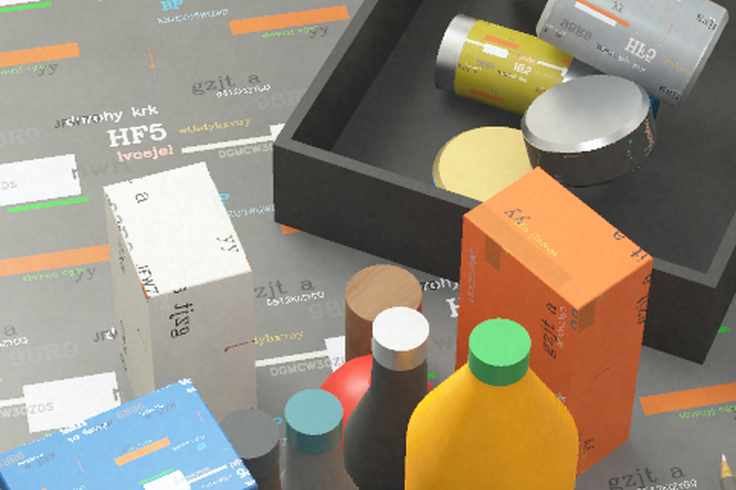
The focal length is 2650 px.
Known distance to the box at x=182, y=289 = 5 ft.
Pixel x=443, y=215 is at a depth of 5.6 ft.
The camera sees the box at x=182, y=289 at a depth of 5 ft.
